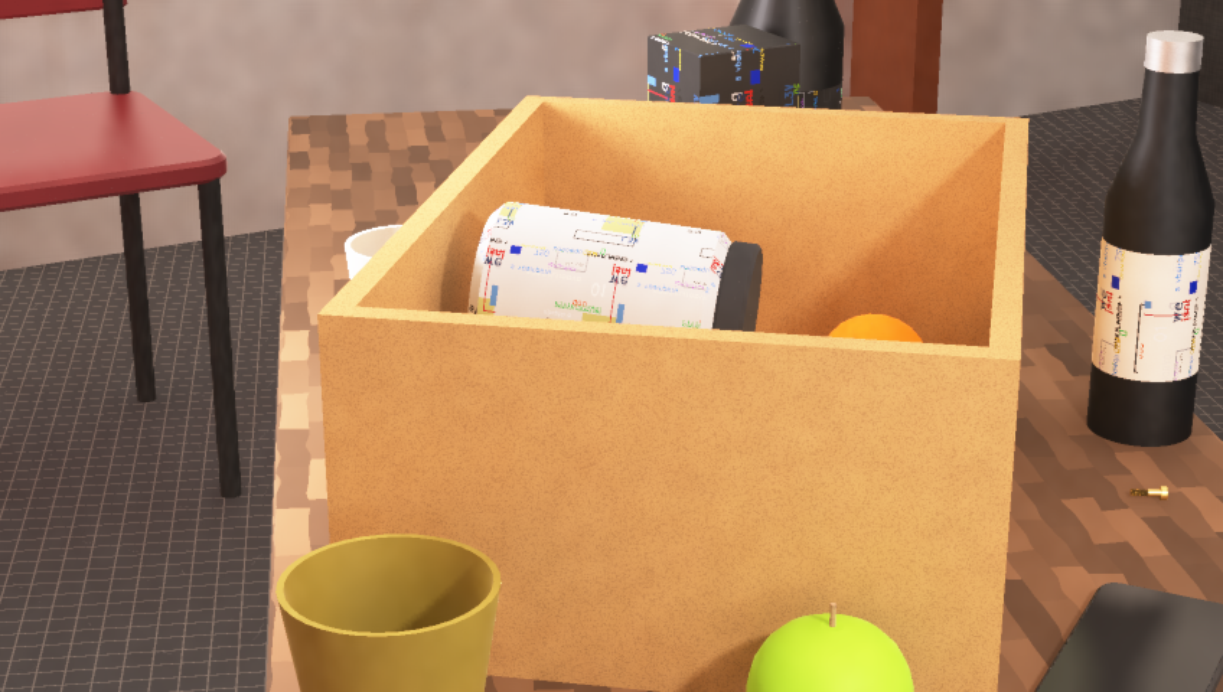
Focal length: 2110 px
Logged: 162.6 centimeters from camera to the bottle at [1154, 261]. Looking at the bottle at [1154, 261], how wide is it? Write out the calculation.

Distance = 162.6 cm (your figure)
Edge pixels: (1101, 233), (1211, 243)
Size in the image = √((1211 - 1101)² + (243 - 233)²) = 110 px
True size = distance · size in the image / focal length = 162.6 · 110 / 2110 = 8.5 cm
